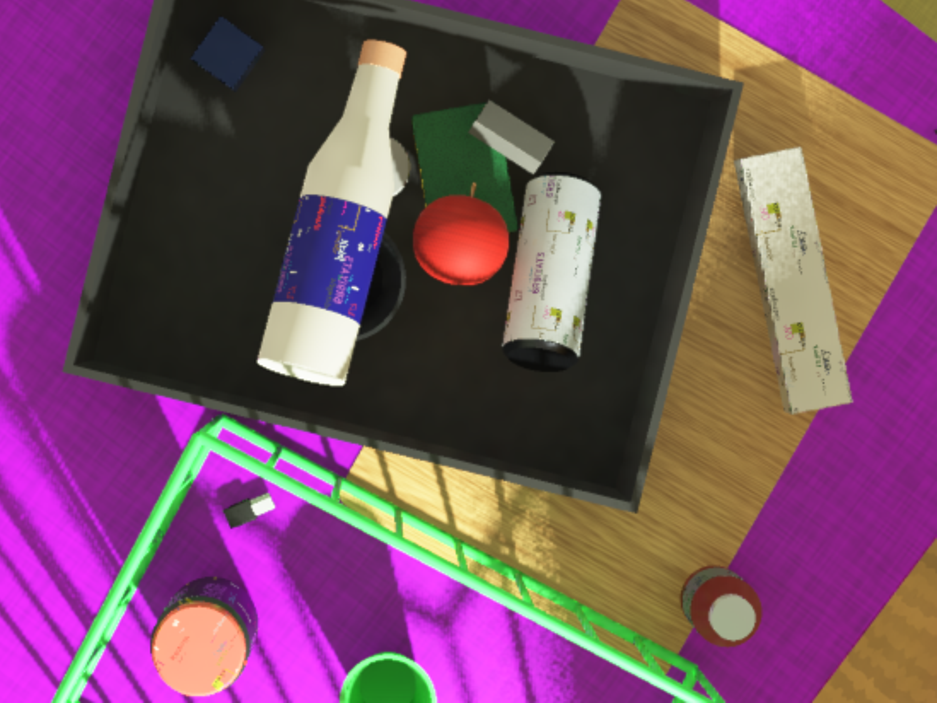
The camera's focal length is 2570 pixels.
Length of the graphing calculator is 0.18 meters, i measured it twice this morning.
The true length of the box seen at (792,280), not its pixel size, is 0.18 meters.
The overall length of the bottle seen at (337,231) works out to 0.24 meters.
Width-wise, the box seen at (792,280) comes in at 0.05 meters.
